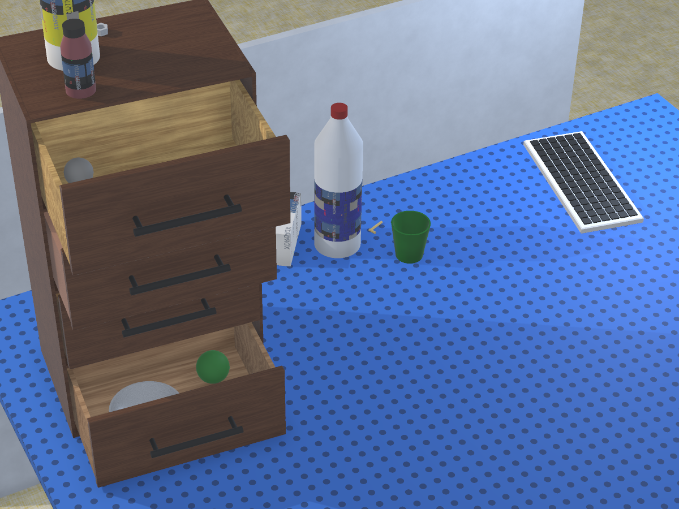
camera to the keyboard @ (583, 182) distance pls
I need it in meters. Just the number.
2.98
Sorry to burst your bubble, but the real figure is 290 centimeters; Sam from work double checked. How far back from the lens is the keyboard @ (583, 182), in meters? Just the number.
2.9
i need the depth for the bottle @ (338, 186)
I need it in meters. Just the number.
2.64
